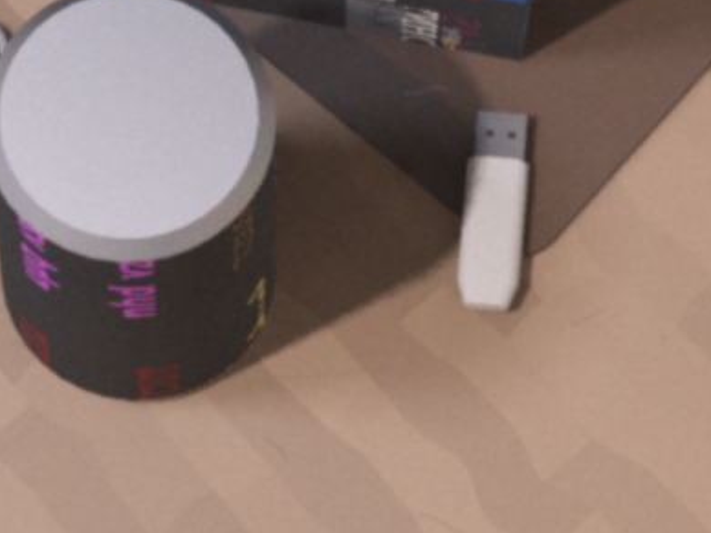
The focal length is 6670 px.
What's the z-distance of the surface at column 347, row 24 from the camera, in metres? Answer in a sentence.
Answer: Measured from the camera, the surface at column 347, row 24 is 1.62 meters away.
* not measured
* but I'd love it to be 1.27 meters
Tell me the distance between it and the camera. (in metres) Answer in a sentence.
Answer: The surface at column 347, row 24 sits 1.62 meters from the camera.
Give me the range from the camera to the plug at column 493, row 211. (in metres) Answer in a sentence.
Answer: The plug at column 493, row 211 has a depth from the camera of 1.6 meters.
